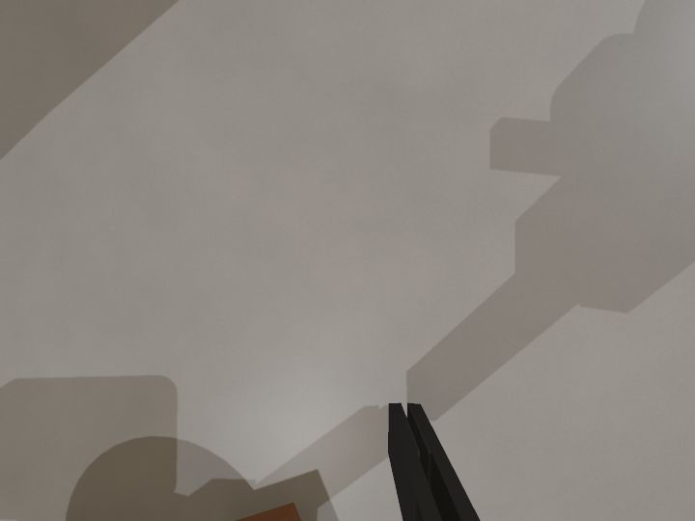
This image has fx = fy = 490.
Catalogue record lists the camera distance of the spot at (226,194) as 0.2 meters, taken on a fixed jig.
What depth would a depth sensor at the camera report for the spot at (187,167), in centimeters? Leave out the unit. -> 20.3
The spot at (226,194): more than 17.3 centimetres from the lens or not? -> Yes.
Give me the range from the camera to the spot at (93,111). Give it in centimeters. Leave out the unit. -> 20.9
